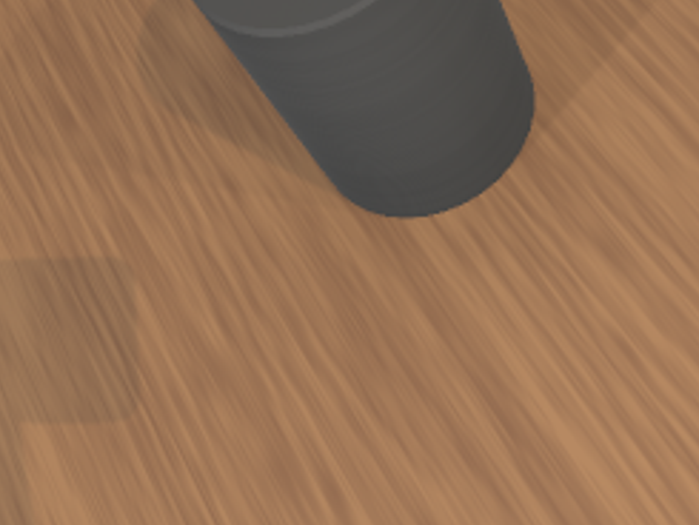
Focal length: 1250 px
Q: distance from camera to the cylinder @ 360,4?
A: The depth of the cylinder @ 360,4 is 165 millimetres.
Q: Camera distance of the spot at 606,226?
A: Seen from the camera, the spot at 606,226 lies at a depth of 202 millimetres.
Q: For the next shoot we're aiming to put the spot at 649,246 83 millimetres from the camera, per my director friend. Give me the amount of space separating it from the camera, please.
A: Along the camera's viewing axis, the spot at 649,246 is 198 millimetres out.
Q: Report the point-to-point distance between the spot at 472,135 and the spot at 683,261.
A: The direct distance between the spot at 472,135 and the spot at 683,261 works out to 38 millimetres.
